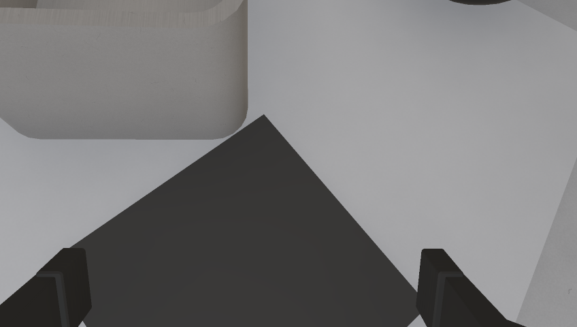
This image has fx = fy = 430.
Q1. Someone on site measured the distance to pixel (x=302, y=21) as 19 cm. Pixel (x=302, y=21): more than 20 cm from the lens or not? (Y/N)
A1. N

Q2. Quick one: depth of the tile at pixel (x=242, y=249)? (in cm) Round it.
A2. 15 cm

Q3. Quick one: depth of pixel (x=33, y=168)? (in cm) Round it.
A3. 16 cm

